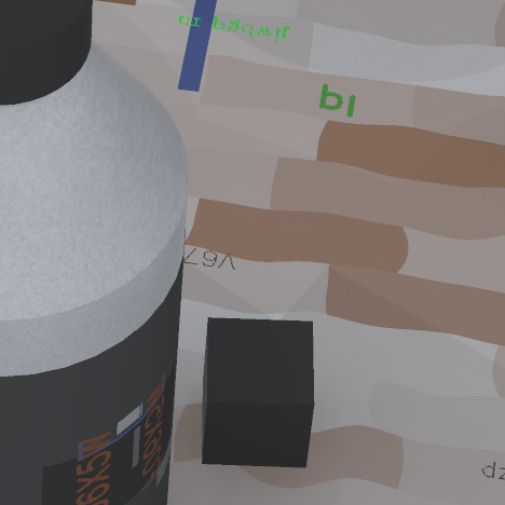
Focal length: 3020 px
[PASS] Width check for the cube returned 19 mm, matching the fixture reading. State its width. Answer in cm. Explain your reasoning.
Physical size = 1.9 cm (your figure)
No estimate is needed, so the answer is 1.9 cm.
